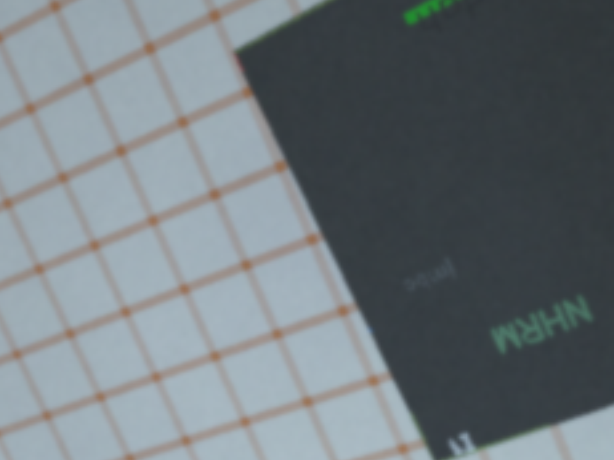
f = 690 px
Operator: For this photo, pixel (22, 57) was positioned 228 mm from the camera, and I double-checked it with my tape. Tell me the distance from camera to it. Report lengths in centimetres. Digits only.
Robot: 22.8
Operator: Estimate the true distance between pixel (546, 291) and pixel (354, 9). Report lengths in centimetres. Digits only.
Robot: 5.4
